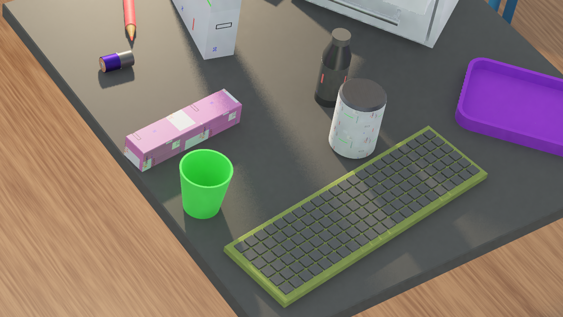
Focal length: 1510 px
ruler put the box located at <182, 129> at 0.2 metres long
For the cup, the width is 0.07 metres.
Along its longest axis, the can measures 0.13 metres.
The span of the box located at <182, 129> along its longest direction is 0.2 metres.
